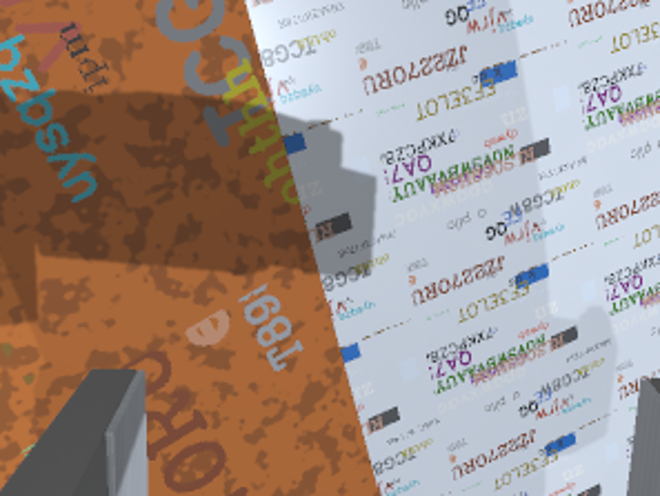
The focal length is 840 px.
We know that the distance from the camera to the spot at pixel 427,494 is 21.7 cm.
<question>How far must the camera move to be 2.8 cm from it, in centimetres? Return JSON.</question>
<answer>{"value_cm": 18.9}</answer>
